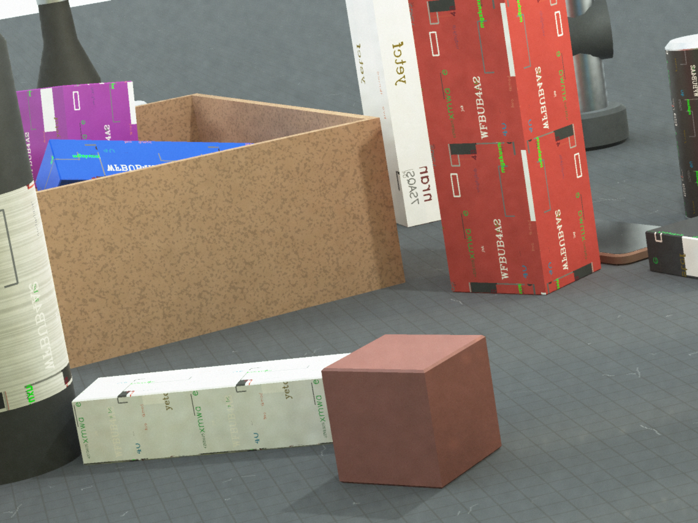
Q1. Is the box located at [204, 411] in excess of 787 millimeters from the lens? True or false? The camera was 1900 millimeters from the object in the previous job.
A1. true

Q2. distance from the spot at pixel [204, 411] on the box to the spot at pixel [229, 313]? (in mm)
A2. 292 millimeters

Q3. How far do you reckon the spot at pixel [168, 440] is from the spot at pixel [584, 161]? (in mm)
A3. 400 millimeters

